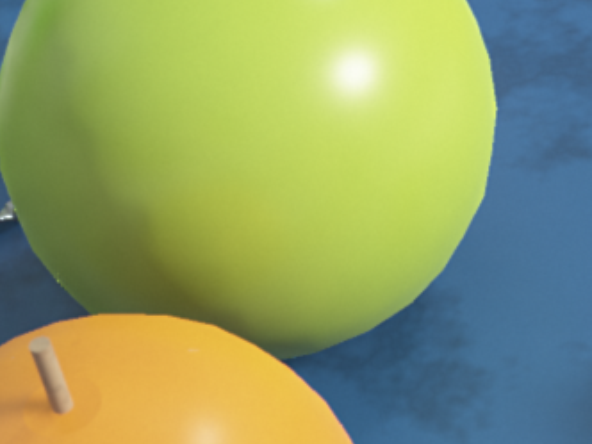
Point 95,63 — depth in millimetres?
272
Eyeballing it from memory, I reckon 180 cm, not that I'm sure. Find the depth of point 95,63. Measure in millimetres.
272
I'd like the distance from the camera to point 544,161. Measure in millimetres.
338
